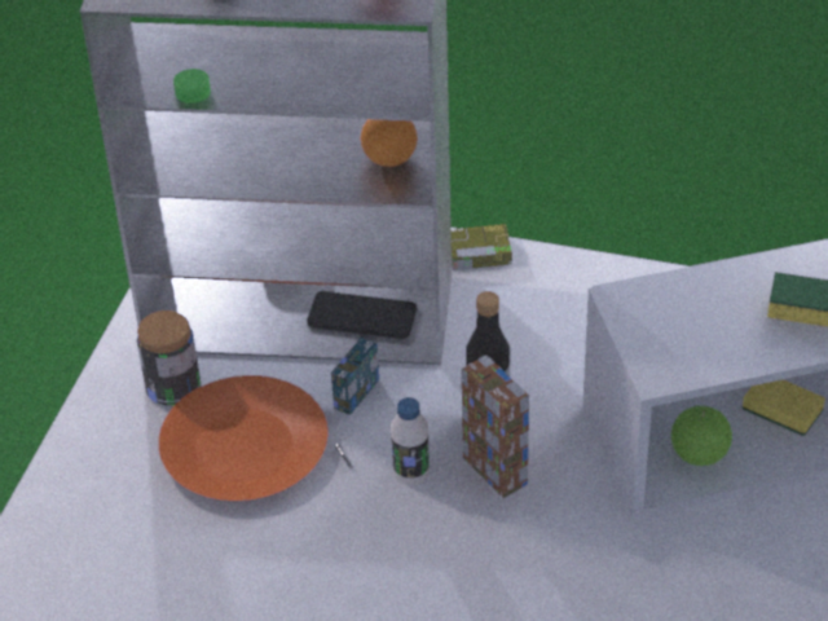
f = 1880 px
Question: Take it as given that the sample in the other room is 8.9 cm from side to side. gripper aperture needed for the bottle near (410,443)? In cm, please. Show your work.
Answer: Depth ≈ 247.6 cm
Endpoints: (392, 442), (427, 440)
Size in pixels = sqrt((427 - 392)^2 + (442 - 440)^2) = 35 px
Physical size = depth * size in pixels / focal length = 247.6 * 35 / 1880 = 4.6 cm
